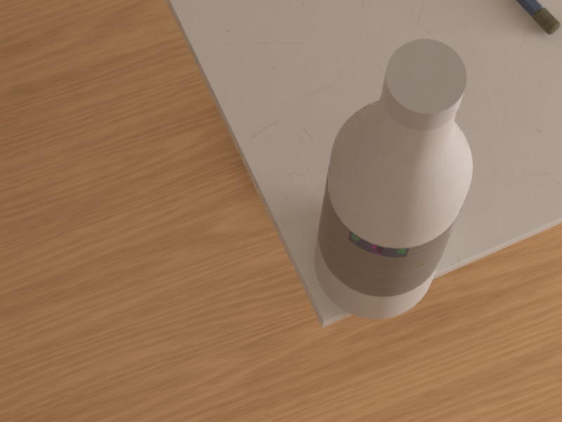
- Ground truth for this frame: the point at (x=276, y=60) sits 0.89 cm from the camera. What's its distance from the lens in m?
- That 0.89 cm doesn't fit this picture. I'd estimate 0.89 m.
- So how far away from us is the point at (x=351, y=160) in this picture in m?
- 0.706 m
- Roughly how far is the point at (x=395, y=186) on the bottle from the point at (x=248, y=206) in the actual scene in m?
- 0.317 m
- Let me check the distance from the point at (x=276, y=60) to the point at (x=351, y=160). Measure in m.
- 0.195 m
